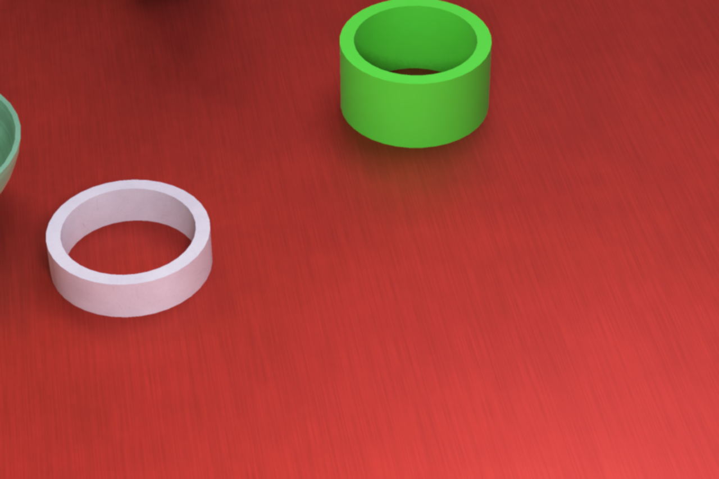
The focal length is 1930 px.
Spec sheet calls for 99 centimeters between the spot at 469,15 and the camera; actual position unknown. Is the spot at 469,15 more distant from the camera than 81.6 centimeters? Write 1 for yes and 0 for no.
1
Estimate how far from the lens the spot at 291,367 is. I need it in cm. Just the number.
103.4
